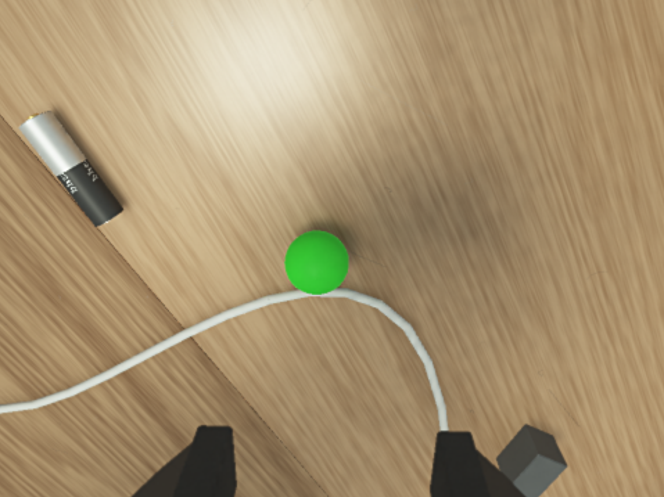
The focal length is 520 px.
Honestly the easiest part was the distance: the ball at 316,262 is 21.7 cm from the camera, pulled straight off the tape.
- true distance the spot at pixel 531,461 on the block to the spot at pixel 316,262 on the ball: 16.1 cm
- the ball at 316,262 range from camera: 21.7 cm
